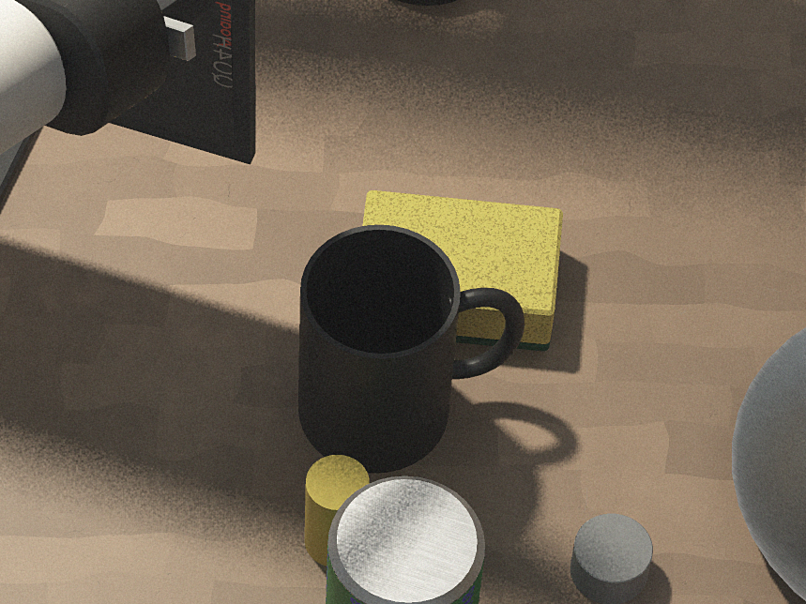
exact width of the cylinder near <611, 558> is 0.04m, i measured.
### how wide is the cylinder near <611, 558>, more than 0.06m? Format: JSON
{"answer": false}

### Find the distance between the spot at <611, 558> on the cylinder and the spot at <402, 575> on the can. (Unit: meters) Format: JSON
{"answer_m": 0.15}

